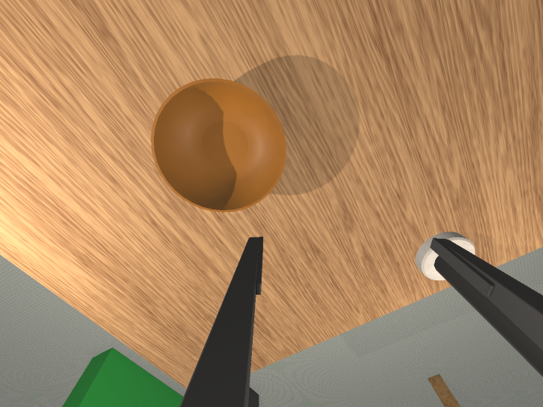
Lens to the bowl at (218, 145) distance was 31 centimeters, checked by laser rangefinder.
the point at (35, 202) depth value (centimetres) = 33
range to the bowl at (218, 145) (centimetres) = 31
